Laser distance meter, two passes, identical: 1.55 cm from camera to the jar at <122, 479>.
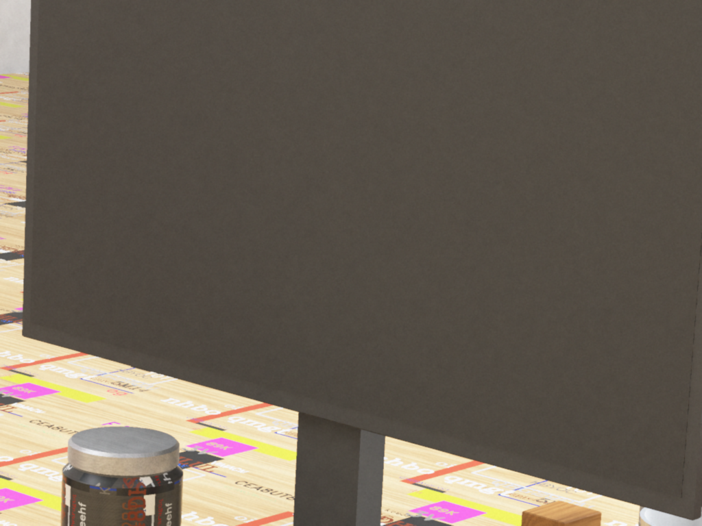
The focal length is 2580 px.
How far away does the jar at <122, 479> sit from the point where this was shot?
Roughly 1.55m. The 1.55 cm figure must have the wrong number or unit.

